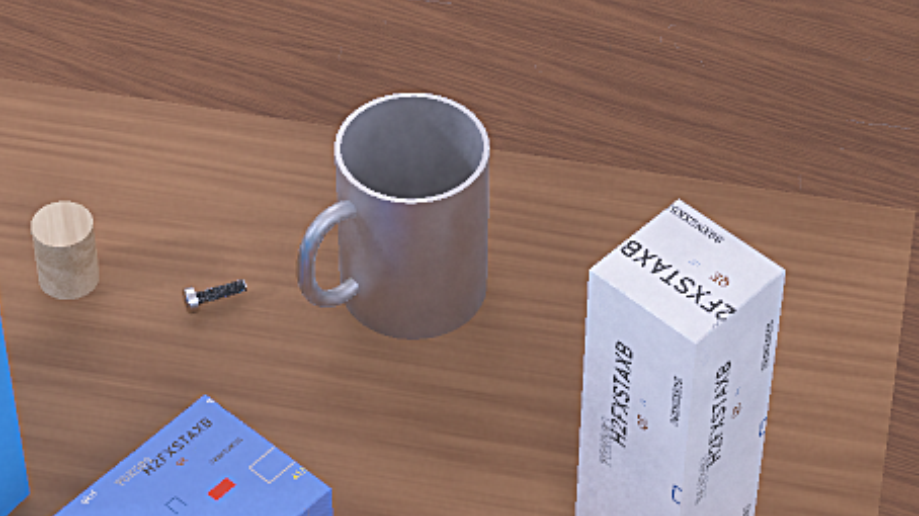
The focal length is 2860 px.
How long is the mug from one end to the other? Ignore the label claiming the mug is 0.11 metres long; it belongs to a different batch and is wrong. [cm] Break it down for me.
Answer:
Depth ≈ 159.7 cm
Opposite edges: (391, 336), (396, 95)
Size in the image = √((396 − 391)² + (336 − 95)²) = 241 px
Real size = depth × size in the image ÷ focal length = 159.7 × 241 ÷ 2860 = 13.5 cm
